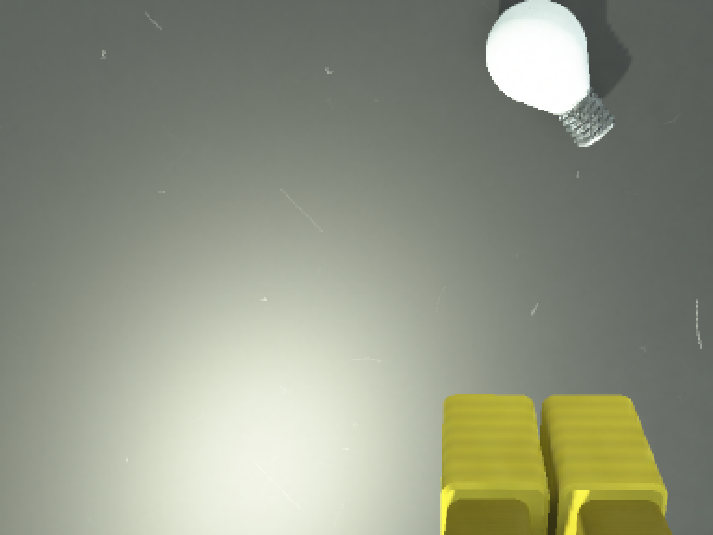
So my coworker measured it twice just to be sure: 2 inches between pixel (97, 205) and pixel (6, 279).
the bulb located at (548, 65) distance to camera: 10 inches
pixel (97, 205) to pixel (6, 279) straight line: 2 inches
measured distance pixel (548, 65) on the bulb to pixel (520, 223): 3 inches
